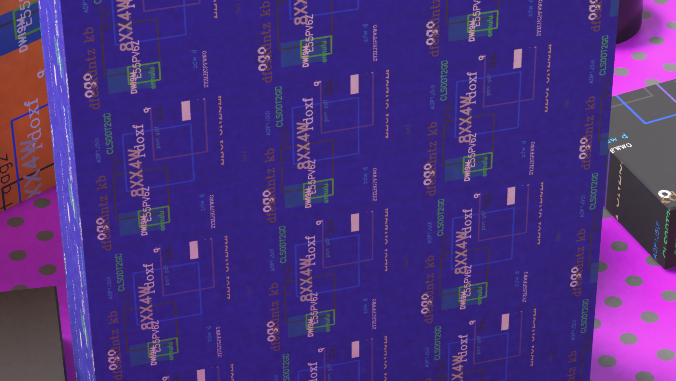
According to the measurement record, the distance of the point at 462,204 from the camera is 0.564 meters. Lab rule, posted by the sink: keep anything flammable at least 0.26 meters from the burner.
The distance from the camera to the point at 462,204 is 0.564 meters.
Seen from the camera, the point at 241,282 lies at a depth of 0.559 meters.
